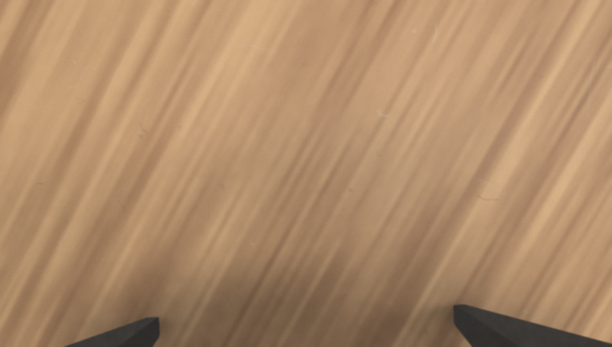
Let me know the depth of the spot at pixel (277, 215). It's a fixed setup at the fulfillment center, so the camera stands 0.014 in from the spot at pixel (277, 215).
Roughly 3.6 in. The 0.014 in figure must have the wrong number or unit.
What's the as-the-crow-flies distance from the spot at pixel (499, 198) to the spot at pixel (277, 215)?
2.9 in
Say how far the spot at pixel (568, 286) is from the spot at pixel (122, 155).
6.1 in
